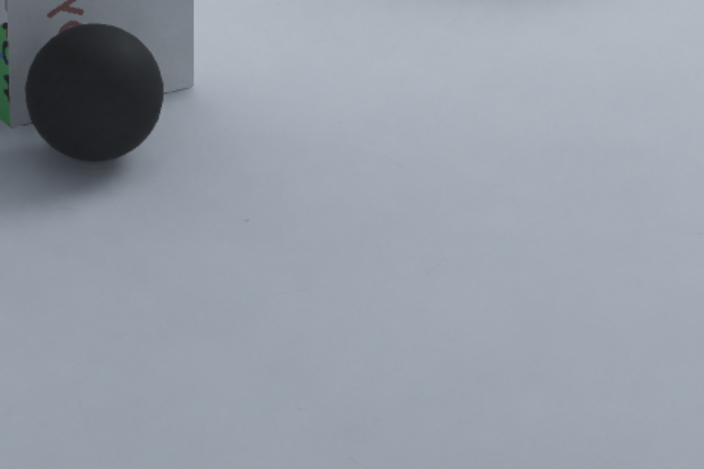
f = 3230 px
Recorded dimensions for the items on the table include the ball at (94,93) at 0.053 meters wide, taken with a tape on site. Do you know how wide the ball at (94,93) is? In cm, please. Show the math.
Real size = 5.3 cm (as stated)
So the width is 5.3 cm.
